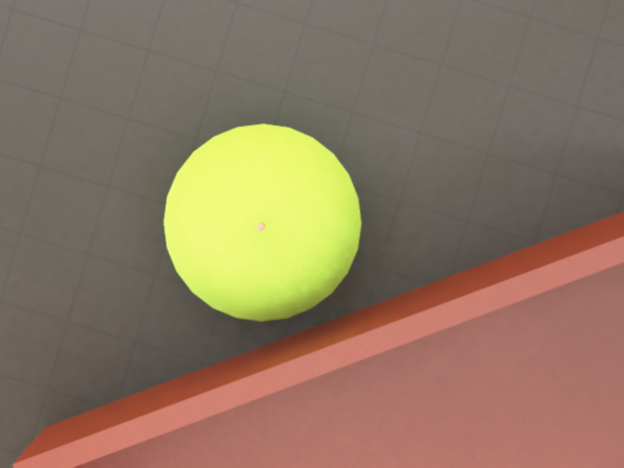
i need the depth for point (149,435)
22.2 in
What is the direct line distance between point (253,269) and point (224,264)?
0.4 in
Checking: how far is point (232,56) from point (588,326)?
5.7 in
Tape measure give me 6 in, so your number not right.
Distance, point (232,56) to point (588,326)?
6 in
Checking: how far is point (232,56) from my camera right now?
26.1 in
